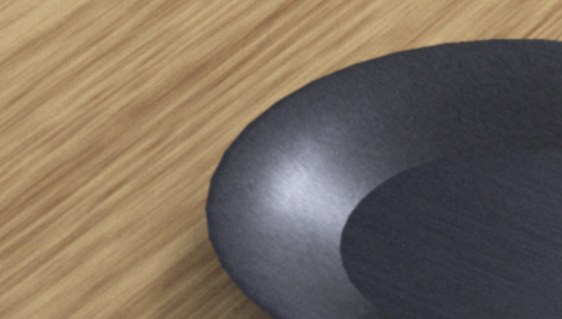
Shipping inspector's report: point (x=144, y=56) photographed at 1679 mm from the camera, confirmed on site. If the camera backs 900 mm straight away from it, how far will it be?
2579 mm
